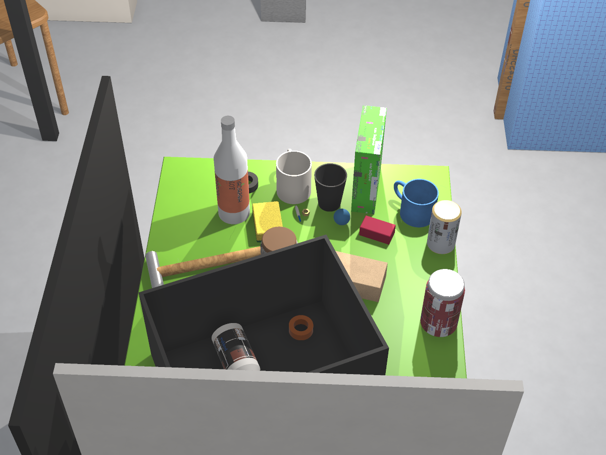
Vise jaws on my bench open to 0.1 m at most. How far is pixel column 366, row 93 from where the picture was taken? The depth is 3.76 m.
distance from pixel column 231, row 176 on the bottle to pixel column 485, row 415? ~0.86 m
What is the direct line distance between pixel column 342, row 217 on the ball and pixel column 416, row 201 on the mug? That's roughly 0.2 m.
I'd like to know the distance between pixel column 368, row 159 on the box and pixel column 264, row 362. 0.52 m or so.
